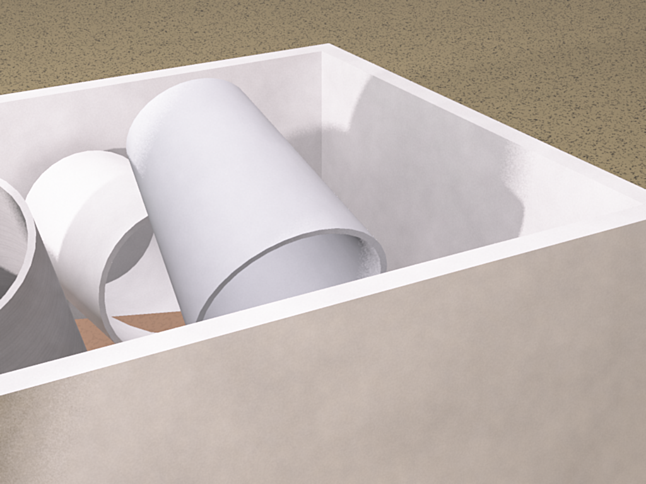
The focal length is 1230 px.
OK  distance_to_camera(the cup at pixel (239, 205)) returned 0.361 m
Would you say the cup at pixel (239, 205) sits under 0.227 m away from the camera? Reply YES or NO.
NO
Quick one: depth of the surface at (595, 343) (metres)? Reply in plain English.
The depth is 0.386 m.
